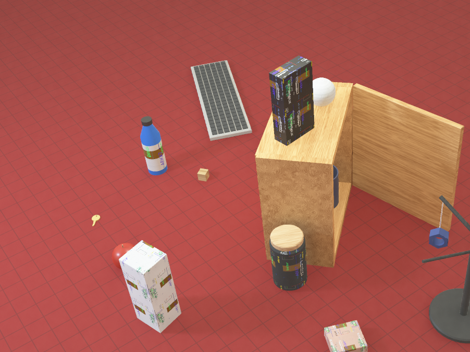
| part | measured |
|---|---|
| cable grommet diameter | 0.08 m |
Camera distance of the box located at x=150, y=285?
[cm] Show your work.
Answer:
Actual span ≈ 10.3 cm
Opposite edges: (130, 293), (172, 279)
Span in the image = √((172 - 130)² + (293 - 279)²) = 44 px
Focal length ≈ 700 px
Distance = focal length × actual span / span in the image = 700 × 10.3 / 44 = 163.9 cm
